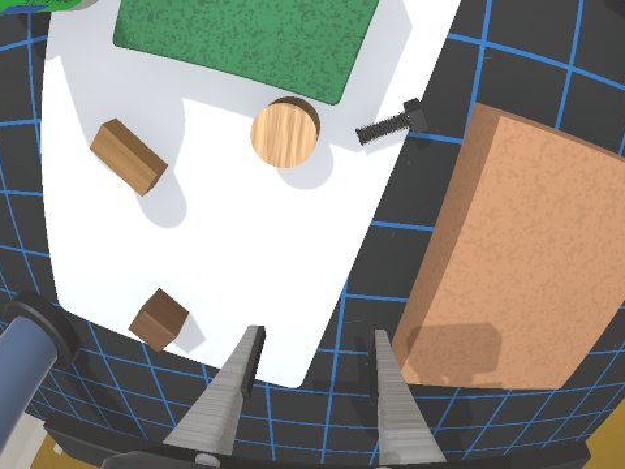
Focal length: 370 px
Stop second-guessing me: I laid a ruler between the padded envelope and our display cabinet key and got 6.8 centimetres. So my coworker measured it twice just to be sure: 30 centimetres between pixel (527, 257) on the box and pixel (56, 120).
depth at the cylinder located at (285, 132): 17 centimetres
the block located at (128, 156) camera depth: 19 centimetres
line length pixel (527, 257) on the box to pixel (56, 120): 30 centimetres
